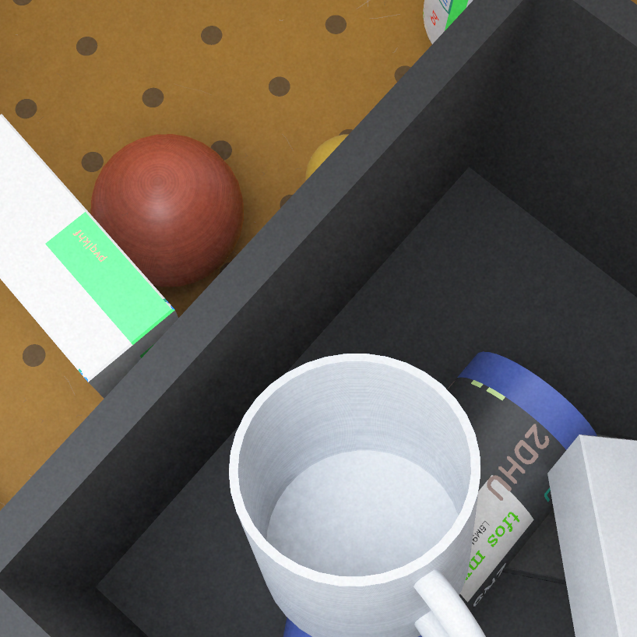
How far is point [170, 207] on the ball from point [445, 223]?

That's roughly 146mm.

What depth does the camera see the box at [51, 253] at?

Approximately 351mm.

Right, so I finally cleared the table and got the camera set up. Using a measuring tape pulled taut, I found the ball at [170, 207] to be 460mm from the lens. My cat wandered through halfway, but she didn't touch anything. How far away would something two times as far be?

Going by the figure you gave, it's 920mm.

